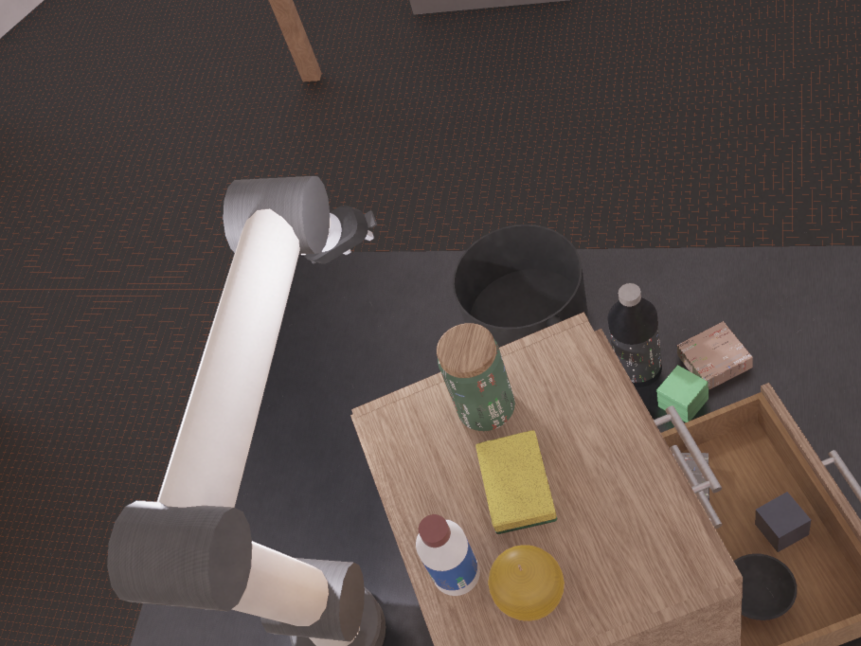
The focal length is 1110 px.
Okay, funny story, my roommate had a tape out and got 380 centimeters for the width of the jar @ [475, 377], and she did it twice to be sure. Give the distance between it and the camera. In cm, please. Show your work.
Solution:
380 centimeters can't be right, so I'll go by the picture.
Real span ≈ 6.3 cm
Opposite edges: (447, 386), (504, 367)
Span in pixels = √((504 − 447)² + (386 − 367)²) = 60 px
Distance from the camera = focal length × real span / span in pixels = 1110 × 6.3 / 60 = 116.5 cm
